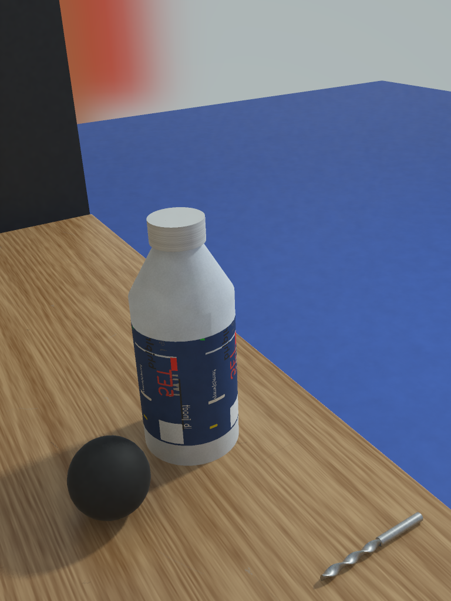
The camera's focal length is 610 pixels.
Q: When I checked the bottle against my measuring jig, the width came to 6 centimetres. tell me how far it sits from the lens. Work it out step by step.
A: Physical size = 6.0 cm (from the question)
Edges: (133, 340), (235, 332)
Size in pixels = √((235 − 133)² + (340 − 332)²) = 102 px
Distance from the camera = focal length × physical size ÷ size in pixels = 610 × 6.0 ÷ 102 = 35.9 cm
